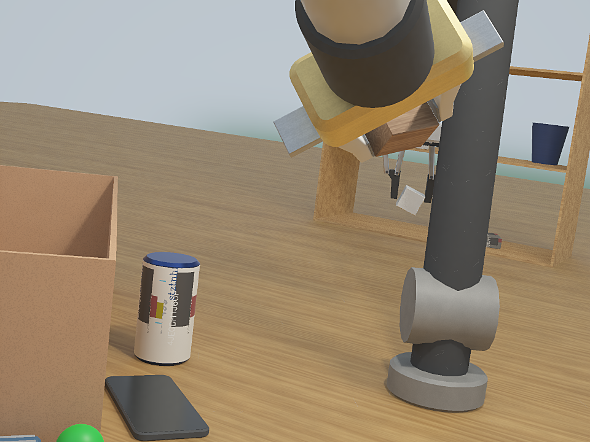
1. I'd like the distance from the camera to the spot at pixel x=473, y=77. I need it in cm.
roughly 91.5 centimetres
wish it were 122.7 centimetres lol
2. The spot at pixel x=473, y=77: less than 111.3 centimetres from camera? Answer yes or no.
yes
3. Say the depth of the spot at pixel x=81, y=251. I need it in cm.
roughly 128.5 centimetres
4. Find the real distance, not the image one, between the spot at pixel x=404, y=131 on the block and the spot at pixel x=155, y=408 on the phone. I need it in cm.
roughly 44.3 centimetres
